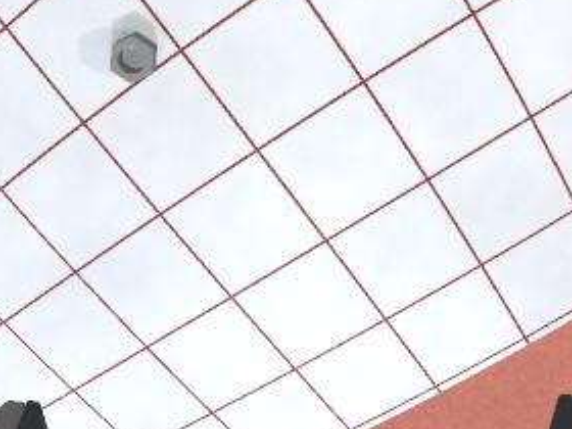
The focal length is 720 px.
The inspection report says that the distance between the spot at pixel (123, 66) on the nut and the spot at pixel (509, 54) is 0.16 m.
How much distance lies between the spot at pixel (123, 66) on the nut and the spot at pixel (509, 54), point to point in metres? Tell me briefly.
I'll go with the given 0.16 m.
